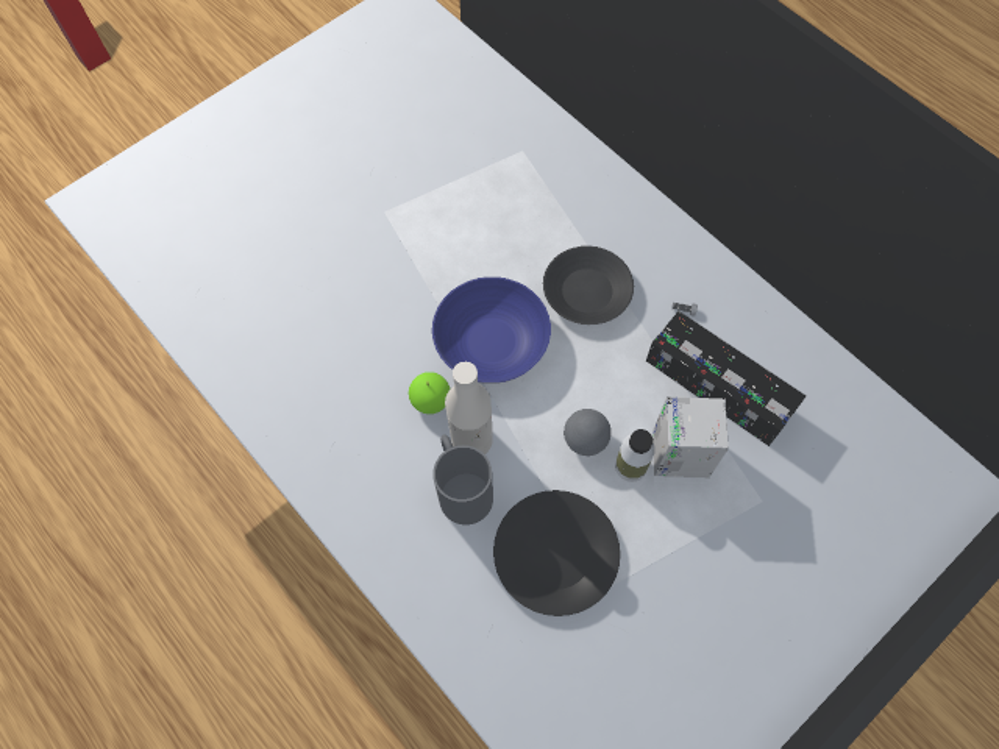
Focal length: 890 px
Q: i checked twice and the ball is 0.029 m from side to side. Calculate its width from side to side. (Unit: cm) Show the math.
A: Physical span = 2.9 cm, as given
No estimate is needed, so the answer is 2.9 cm.
